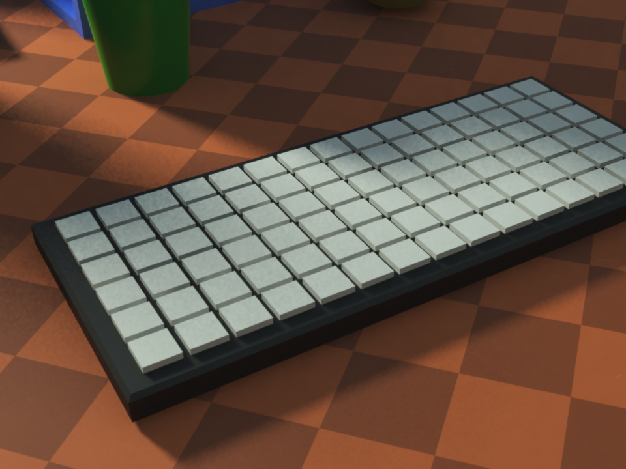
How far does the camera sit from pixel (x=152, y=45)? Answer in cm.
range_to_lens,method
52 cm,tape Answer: 52 cm.
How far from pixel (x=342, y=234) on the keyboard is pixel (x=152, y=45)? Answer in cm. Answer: Straight line: 20.1 cm.
